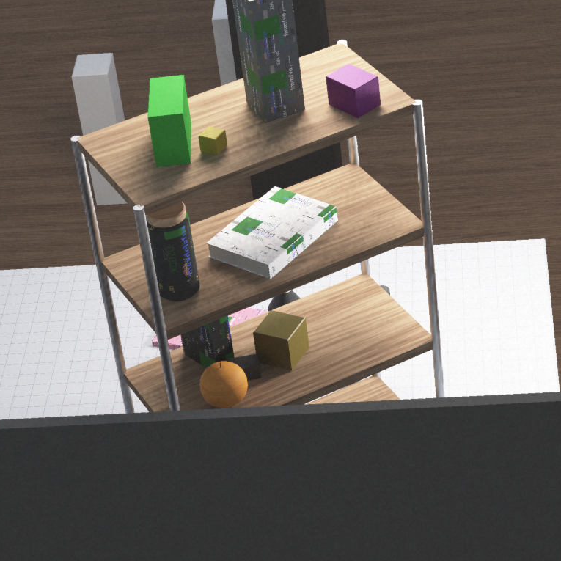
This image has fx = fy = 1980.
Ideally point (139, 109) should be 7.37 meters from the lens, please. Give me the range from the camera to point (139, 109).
6.26 meters

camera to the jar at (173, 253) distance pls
2.95 meters

